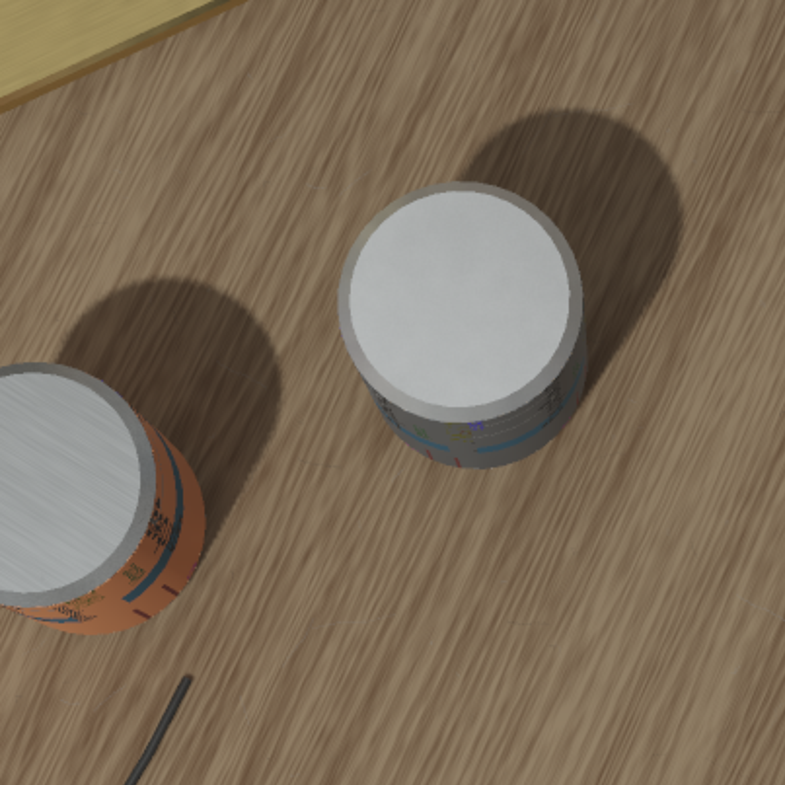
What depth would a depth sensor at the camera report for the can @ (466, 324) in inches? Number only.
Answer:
33.5
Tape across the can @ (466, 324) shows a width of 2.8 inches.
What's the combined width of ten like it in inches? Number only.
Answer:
28
